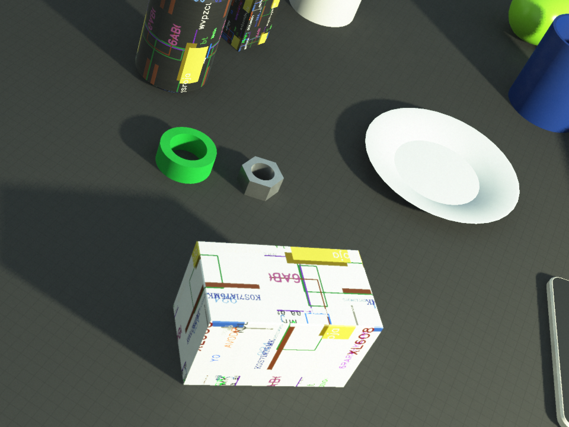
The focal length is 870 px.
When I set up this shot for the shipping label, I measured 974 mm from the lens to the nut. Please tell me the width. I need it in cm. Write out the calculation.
Distance = 97.4 cm, as given
Opposite edges: (239, 171), (280, 185)
Size in pixels = √((280 − 239)² + (185 − 171)²) = 43 px
Actual size = distance × size in pixels ÷ focal length = 97.4 × 43 ÷ 870 = 4.8 cm
